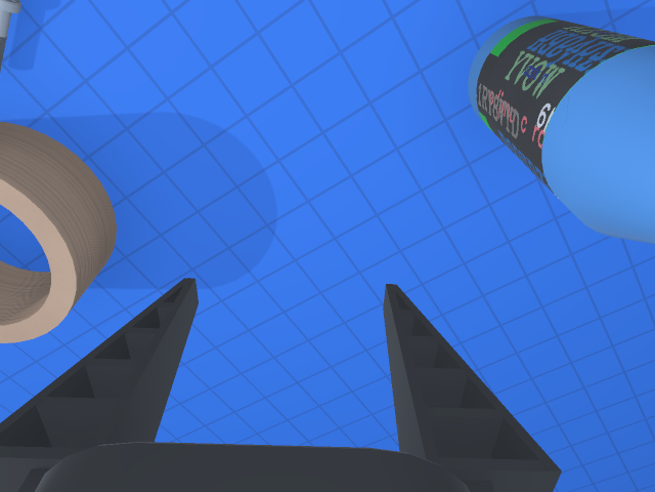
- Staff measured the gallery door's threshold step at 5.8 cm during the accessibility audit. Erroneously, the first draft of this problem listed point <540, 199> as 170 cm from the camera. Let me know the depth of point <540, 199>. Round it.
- 25 cm.
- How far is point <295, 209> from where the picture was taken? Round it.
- 25 cm.
